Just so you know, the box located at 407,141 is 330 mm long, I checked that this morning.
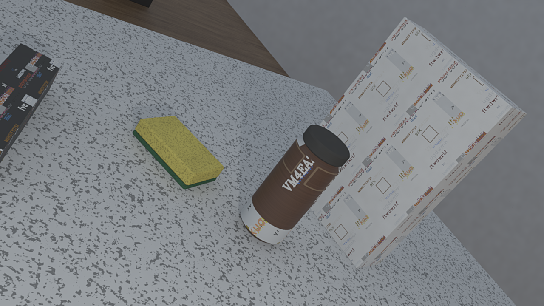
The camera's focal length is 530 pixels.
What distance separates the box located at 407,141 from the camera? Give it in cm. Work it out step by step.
True span ≈ 33.0 cm (from the question)
Endpoints: (327, 231), (466, 63)
Apparent span = √((466 - 327)² + (231 - 63)²) = 218 px
Distance from the camera = focal length × true span / apparent span = 530 × 33.0 / 218 = 80.2 cm
